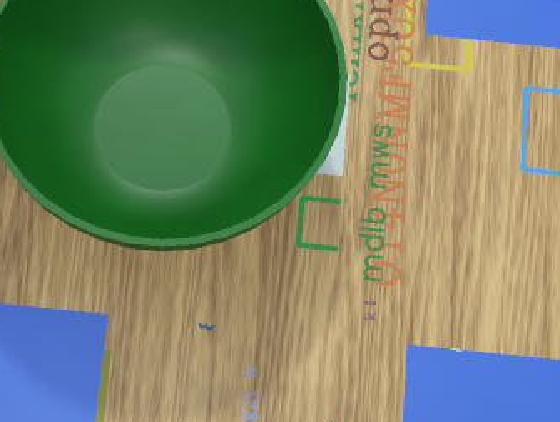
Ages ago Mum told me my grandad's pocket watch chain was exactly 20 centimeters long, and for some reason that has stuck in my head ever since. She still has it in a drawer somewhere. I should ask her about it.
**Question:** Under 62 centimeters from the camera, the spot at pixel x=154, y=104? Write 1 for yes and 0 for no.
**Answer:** 0

